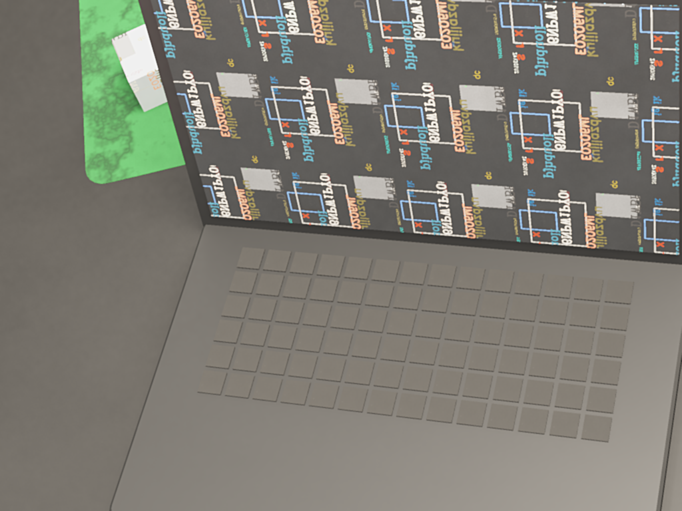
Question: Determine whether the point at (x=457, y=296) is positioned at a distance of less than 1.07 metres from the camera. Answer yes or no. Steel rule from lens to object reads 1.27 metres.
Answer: no

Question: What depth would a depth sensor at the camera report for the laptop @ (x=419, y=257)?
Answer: ~1.3 metres

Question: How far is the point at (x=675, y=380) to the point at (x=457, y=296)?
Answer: ~0.2 metres

